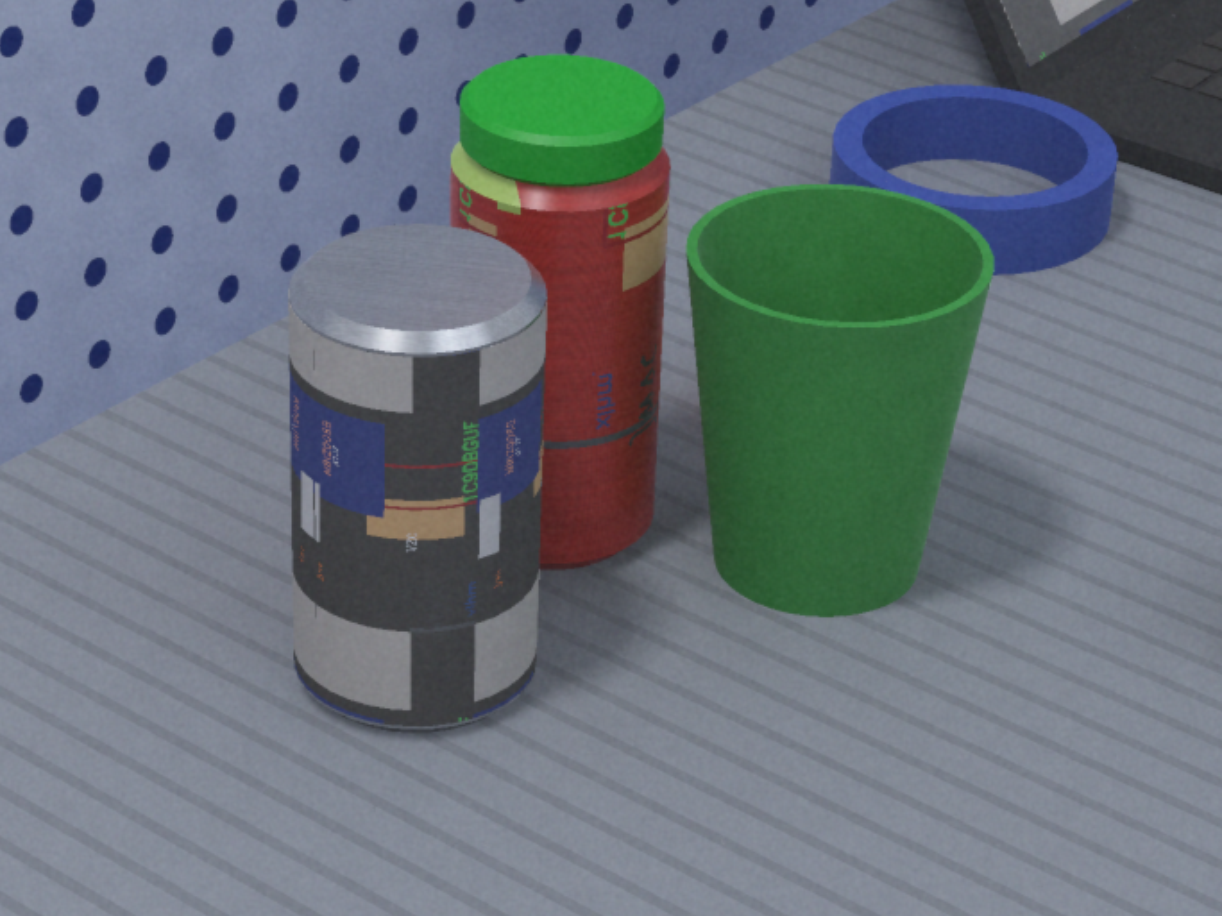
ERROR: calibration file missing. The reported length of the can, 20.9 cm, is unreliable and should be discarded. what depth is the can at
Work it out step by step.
Physical size ≈ 13.4 cm
Edge pixels: (417, 224), (417, 732)
Apparent size = 732 - 224 = 508 px
Focal length ≈ 3590 px
Depth = focal length · physical size / apparent size = 3590 · 13.4 / 508 = 94.7 cm
